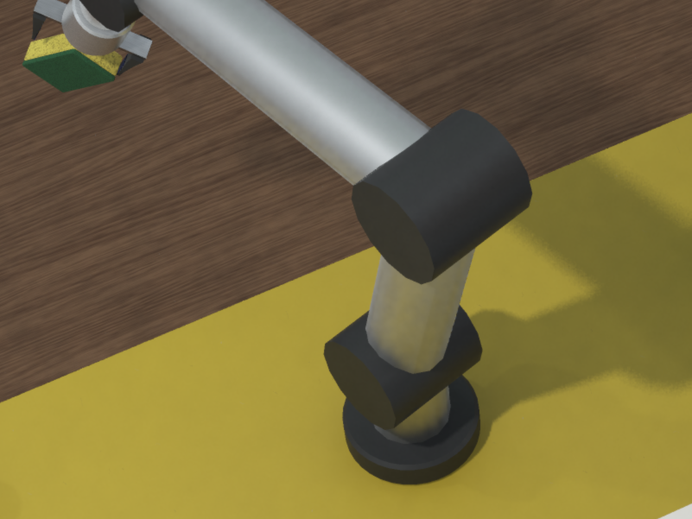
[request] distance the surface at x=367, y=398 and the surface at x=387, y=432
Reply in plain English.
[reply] My estimate is 8 cm.
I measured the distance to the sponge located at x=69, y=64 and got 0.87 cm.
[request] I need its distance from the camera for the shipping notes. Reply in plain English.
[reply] It looks closer to 270 cm, so I'd double-check that 0.87 cm.
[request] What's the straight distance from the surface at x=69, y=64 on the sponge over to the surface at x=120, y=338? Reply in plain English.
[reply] They're about 93 cm apart.
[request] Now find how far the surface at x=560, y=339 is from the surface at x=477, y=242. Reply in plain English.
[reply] It comes to 50 cm.
